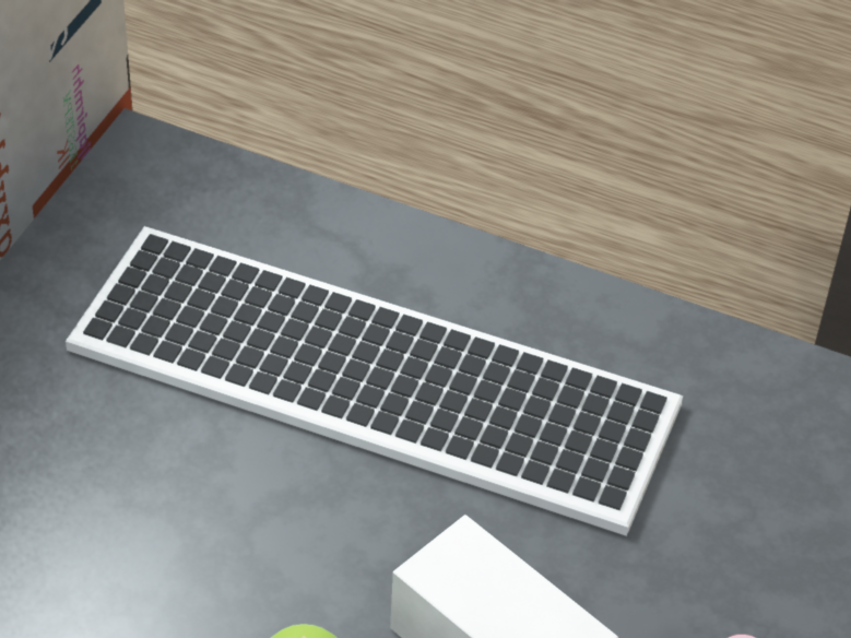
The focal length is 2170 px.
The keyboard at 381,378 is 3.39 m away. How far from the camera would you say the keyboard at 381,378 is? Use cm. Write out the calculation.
Depth ≈ 339.0 cm (given)
Answer: 339.0 cm
